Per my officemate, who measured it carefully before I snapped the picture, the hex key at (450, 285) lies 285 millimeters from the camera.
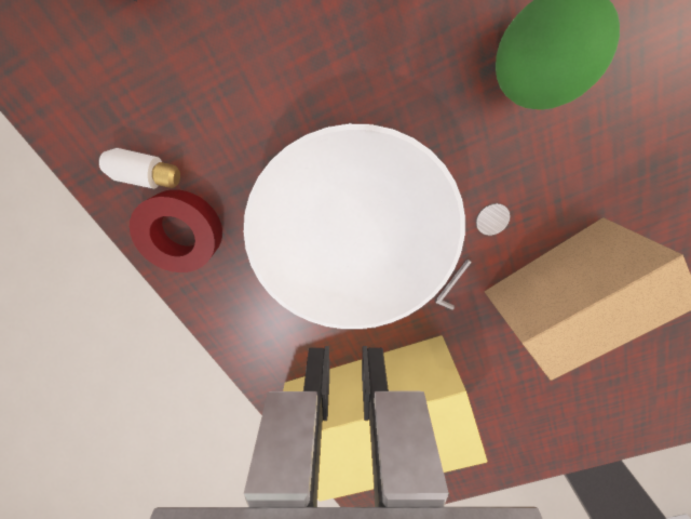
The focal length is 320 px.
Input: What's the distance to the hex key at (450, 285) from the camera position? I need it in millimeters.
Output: 285 millimeters.
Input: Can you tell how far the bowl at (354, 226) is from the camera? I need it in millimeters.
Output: 257 millimeters.
